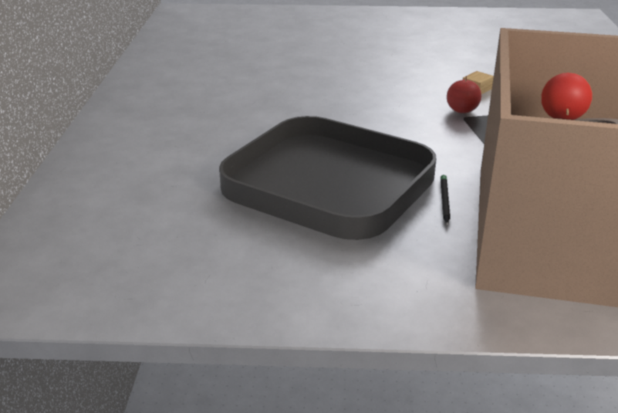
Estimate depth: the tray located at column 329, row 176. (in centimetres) 110
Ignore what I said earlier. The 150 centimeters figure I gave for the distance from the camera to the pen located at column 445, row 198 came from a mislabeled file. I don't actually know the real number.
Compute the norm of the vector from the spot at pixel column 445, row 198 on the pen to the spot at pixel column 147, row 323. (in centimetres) 44.7
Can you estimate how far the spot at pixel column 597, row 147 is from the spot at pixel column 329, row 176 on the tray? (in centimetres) 43.6
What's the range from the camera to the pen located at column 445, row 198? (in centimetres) 103.1
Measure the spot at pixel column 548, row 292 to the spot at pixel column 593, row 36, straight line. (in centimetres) 36.1
